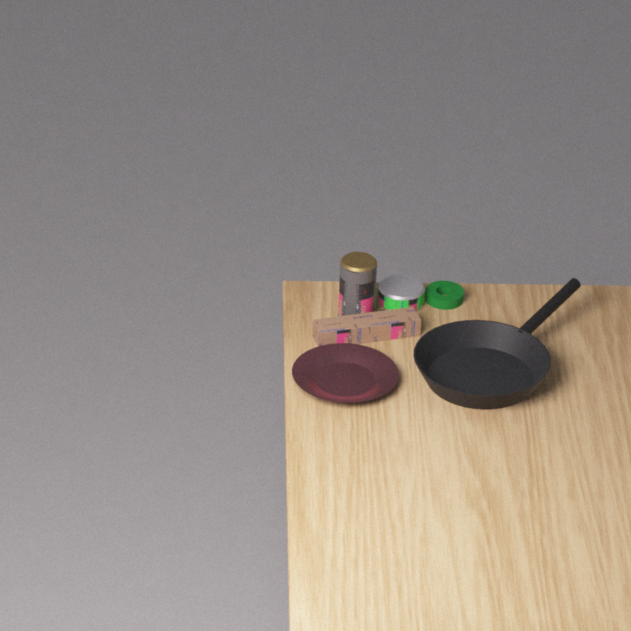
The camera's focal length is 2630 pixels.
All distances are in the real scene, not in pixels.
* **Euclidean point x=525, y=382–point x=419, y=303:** 0.3 m
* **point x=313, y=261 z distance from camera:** 6.5 m
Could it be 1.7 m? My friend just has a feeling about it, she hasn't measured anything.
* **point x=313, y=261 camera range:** 6.5 m
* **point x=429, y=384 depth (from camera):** 4.6 m
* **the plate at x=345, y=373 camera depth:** 4.6 m
